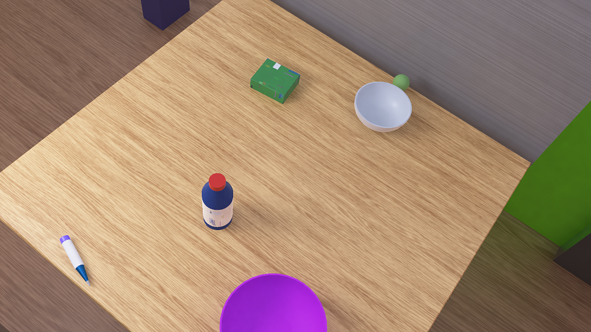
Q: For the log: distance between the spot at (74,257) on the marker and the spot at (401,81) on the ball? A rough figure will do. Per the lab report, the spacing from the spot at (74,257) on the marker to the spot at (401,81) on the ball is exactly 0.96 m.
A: 0.96 m
